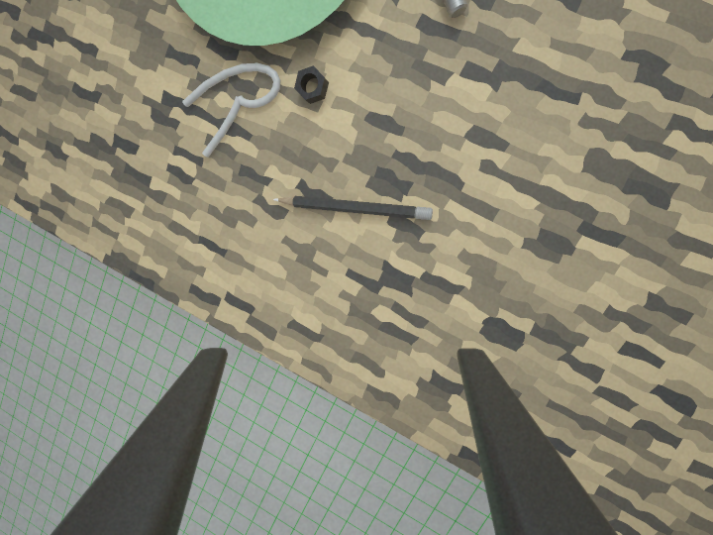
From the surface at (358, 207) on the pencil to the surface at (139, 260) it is 19 centimeters.
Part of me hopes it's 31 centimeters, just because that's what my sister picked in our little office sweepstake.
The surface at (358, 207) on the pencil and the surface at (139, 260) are 19 centimeters apart.
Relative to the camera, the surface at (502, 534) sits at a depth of 7 centimeters.
